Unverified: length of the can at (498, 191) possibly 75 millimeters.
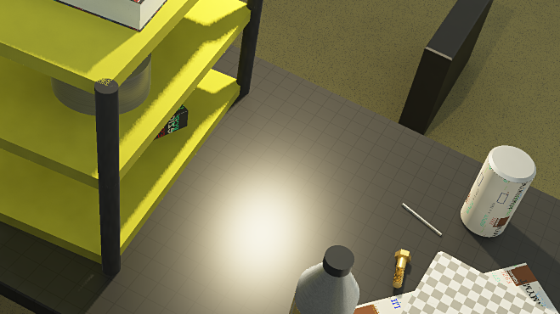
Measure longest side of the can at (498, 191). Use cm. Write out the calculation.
Distance ≈ 105.2 cm
Endpoints: (476, 234), (519, 149)
Size in pixels = √((519 − 476)² + (234 − 149)²) = 95 px
Focal length ≈ 790 px
Physical size = distance × size in pixels / focal length = 105.2 × 95 / 790 = 12.7 cm
